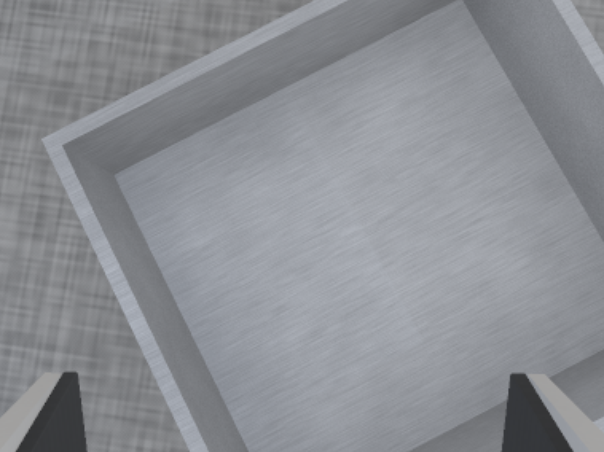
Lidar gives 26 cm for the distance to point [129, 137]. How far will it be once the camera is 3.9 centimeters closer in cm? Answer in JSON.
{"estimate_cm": 22.1}
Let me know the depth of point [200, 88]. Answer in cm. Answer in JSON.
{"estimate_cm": 24.7}
